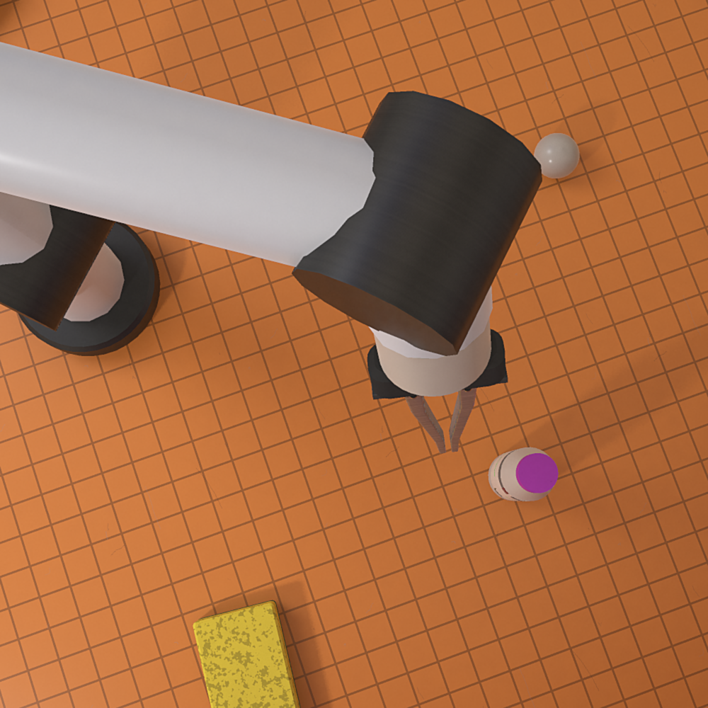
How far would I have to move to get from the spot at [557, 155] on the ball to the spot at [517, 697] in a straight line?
46.6 centimeters
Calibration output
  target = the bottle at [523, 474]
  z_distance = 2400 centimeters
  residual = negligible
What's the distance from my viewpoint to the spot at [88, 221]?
It's about 73.7 centimeters away.
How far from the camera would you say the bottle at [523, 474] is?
It looks closer to 79.5 centimeters, so I'd double-check that 2400 centimeters.
